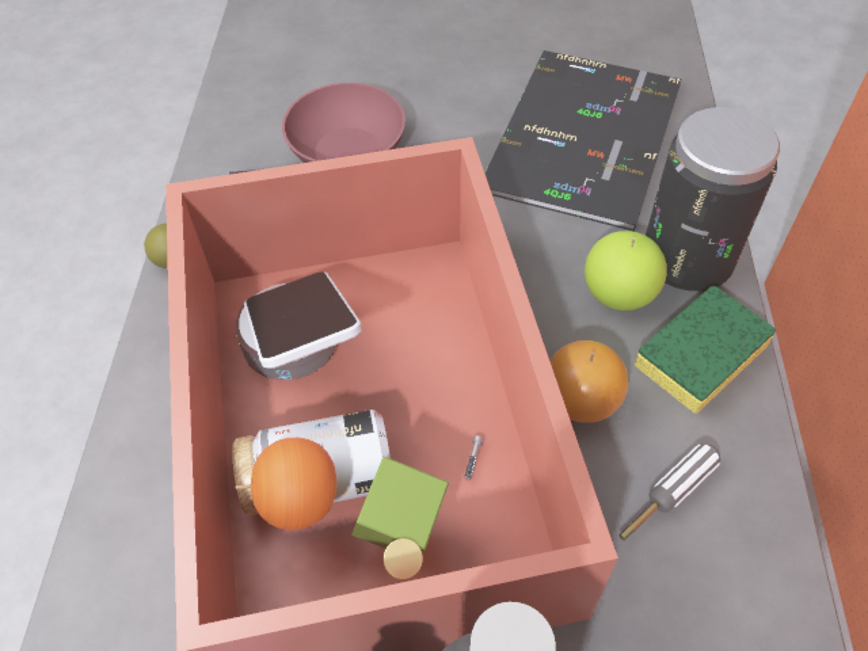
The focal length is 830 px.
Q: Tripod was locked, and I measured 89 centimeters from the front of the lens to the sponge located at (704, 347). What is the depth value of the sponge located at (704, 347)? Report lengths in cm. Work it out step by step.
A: Depth = 89.0 cm (from the question)
No estimate is needed, so the answer is 89.0 cm.
